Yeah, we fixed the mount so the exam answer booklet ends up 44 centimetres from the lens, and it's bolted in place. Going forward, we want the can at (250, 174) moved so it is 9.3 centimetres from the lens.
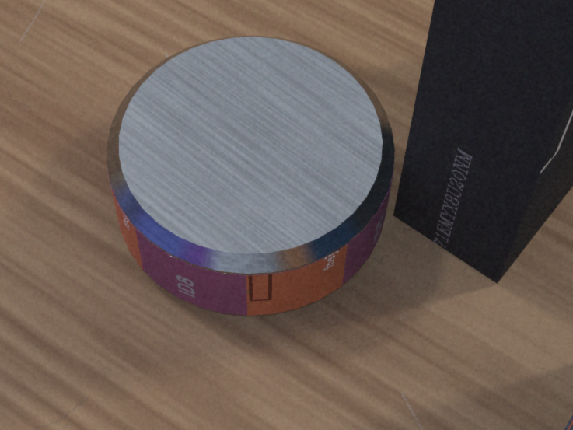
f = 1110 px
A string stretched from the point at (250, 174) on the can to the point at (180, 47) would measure 8.7 centimetres.
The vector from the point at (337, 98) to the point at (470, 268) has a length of 6.7 centimetres.
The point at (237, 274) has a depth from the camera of 30.7 centimetres.
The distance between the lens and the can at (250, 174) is 31.8 centimetres.
